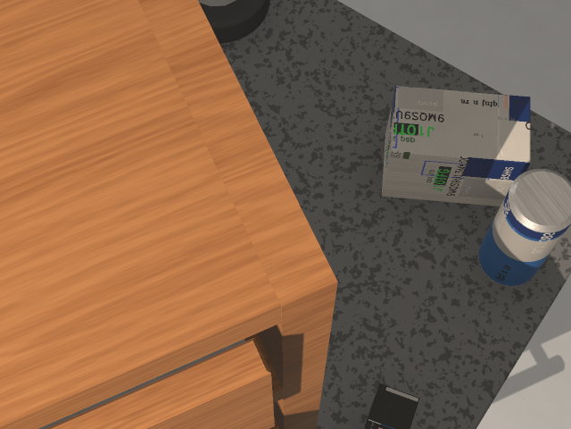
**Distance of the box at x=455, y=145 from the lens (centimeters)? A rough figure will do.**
81 centimeters

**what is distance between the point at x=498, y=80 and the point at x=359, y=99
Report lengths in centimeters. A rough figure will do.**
81 centimeters

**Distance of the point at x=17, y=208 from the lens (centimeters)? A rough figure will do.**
29 centimeters

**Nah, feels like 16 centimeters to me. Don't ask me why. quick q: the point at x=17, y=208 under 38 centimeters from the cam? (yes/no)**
yes

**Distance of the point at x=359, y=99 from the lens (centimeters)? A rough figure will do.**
93 centimeters

